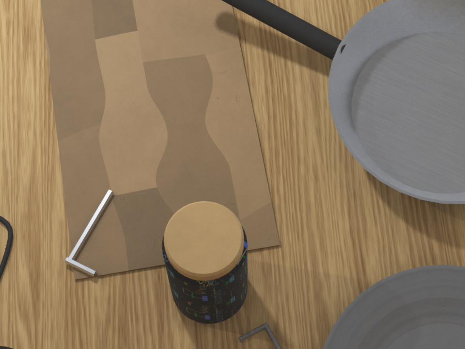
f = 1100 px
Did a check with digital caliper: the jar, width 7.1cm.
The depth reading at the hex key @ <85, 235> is 109cm.
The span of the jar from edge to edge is 7.1cm.
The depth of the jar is 92.9cm.
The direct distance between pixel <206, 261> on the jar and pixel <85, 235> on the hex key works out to 20.4cm.
